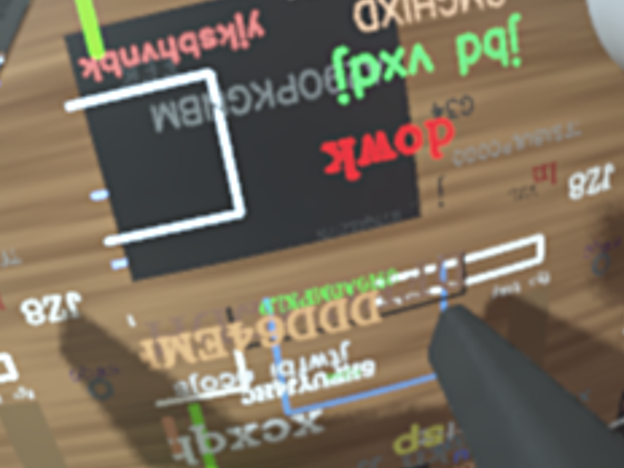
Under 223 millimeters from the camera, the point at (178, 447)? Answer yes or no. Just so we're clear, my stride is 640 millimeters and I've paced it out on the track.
yes

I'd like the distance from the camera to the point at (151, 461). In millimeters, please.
177 millimeters

